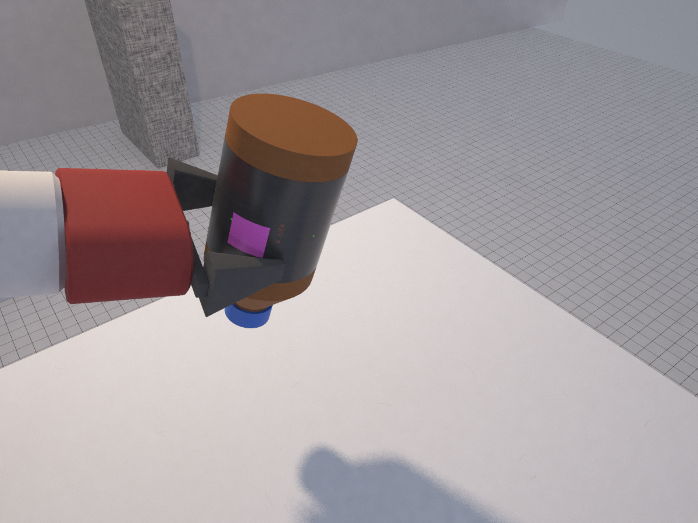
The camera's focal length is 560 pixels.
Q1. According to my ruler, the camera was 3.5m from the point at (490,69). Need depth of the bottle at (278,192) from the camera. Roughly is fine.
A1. 0.28m

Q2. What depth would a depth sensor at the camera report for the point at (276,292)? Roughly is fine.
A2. 0.32m

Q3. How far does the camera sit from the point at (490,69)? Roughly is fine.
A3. 3.5m

